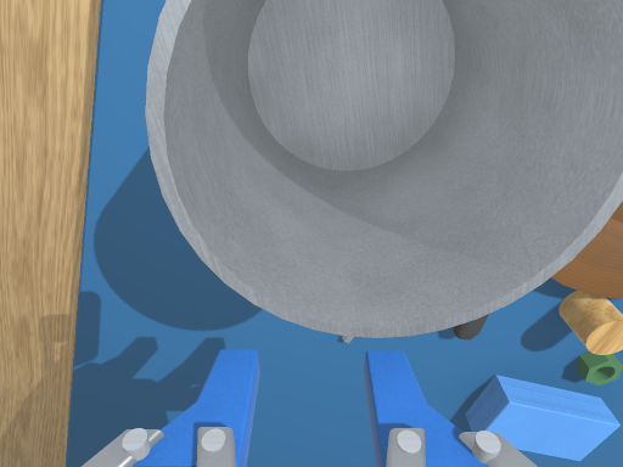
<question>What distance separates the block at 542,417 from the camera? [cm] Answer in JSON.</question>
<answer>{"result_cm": 23.7}</answer>
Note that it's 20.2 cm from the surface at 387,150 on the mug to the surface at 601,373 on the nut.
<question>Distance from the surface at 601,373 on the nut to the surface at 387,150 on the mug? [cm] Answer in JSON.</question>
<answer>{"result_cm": 20.2}</answer>
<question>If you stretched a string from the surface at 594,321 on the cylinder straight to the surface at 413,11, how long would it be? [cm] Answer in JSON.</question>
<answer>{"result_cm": 17.3}</answer>
